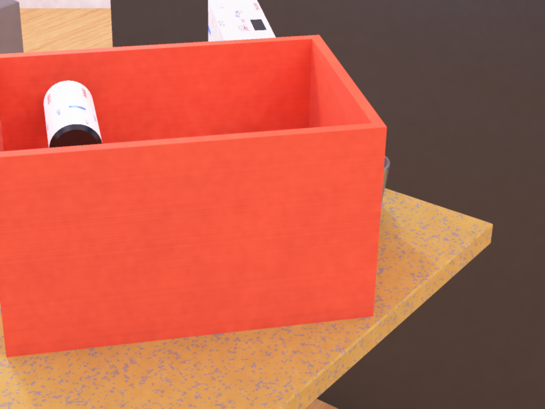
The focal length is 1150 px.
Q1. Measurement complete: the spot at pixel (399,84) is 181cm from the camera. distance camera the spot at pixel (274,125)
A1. about 136cm

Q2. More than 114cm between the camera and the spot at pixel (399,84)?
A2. yes

